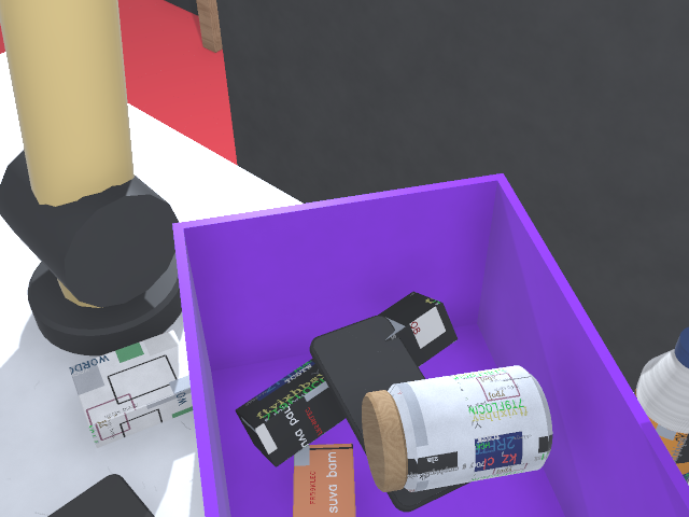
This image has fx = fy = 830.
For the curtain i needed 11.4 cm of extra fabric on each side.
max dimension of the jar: 12.2 cm
